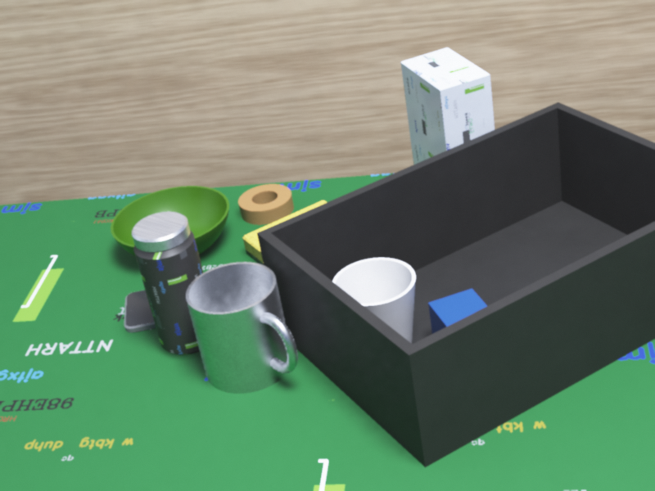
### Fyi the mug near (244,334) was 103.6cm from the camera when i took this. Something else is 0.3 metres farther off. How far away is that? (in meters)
1.336 metres

